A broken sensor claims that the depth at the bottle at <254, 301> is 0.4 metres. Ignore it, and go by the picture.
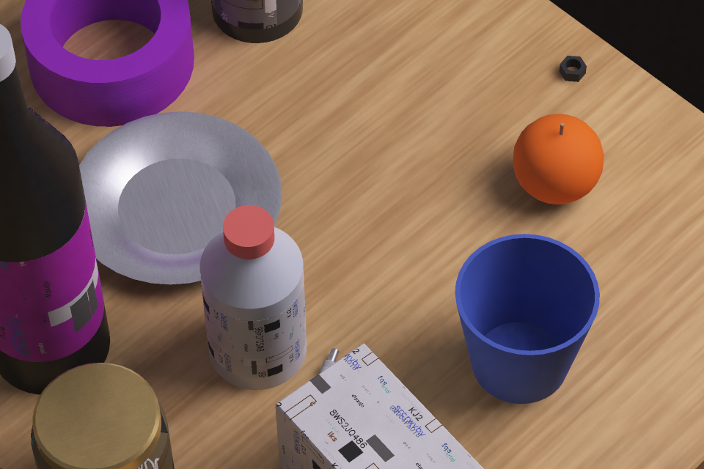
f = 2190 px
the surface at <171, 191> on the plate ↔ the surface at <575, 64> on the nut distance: 0.3 metres.
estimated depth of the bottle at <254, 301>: 1.3 metres.
